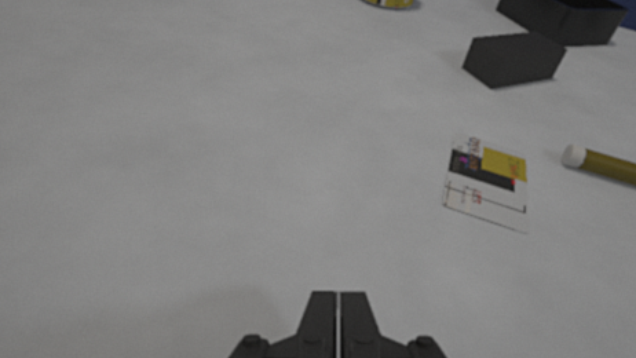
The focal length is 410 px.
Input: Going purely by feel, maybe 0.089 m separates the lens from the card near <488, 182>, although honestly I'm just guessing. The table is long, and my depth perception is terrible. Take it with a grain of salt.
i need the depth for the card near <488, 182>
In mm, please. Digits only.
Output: 268
